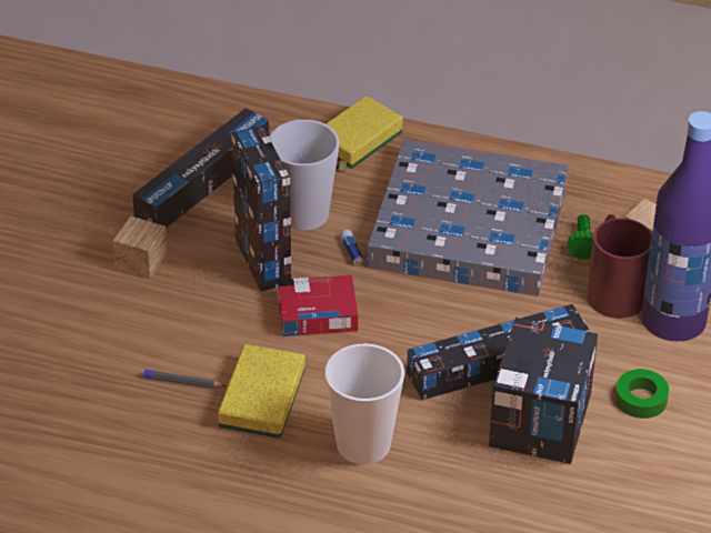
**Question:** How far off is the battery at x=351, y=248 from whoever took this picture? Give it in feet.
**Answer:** About 9.2 feet

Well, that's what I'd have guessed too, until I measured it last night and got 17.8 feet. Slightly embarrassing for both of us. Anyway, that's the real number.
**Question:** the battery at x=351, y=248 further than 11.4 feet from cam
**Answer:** Yes

